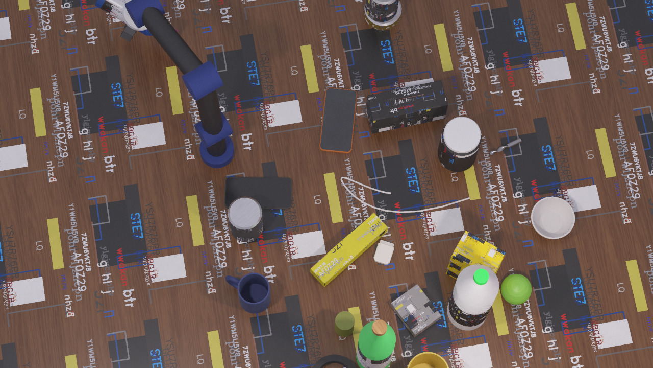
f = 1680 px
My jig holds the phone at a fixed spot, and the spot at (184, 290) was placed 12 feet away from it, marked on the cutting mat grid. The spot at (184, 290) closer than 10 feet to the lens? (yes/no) No.
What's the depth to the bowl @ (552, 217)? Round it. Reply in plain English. The z-distance from the camera to the bowl @ (552, 217) is 12 feet.
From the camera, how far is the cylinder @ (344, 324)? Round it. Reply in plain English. The camera depth at the cylinder @ (344, 324) is 12 feet.
